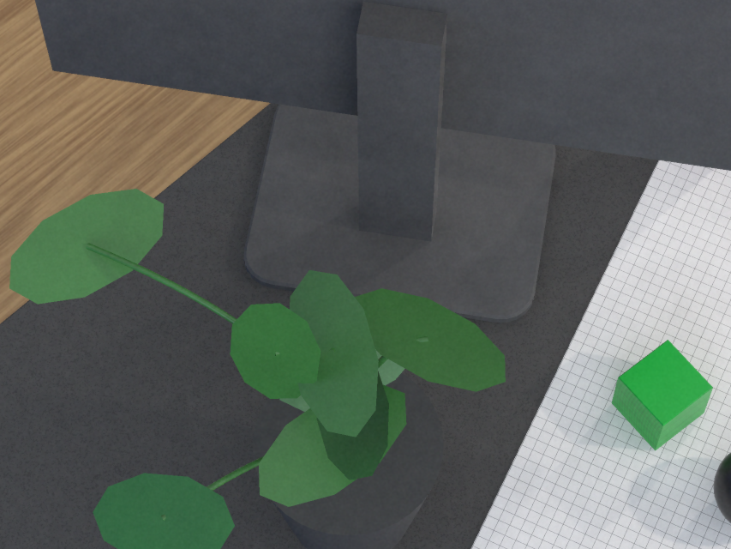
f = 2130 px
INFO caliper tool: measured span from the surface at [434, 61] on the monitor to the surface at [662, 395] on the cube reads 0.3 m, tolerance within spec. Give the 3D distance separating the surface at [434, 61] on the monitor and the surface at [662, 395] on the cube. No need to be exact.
I get 0.3 m.
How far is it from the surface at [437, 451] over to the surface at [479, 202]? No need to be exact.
Straight line: 0.3 m.
